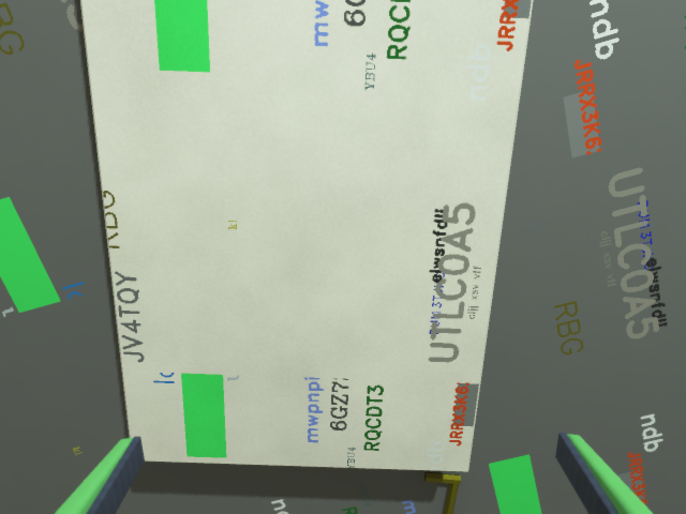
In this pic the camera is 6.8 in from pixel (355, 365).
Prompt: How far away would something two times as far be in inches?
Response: 13.6 in

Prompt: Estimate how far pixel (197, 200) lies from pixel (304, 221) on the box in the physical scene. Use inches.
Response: 1.4 in

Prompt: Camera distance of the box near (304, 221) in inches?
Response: 6.2 in

